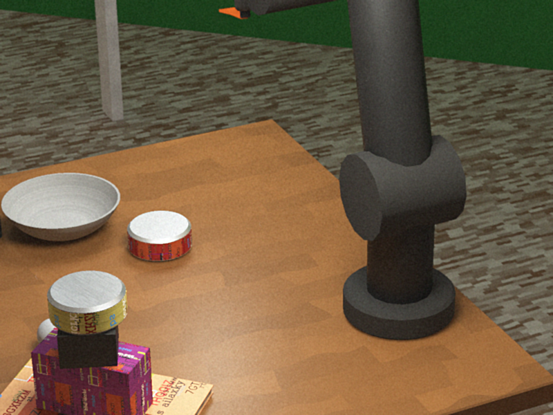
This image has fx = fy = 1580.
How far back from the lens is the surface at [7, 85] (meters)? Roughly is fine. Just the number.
4.9

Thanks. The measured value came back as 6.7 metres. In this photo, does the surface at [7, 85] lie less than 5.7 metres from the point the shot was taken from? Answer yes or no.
no

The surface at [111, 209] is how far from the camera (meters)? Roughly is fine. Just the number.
2.9

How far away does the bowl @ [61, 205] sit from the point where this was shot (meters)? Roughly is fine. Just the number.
3

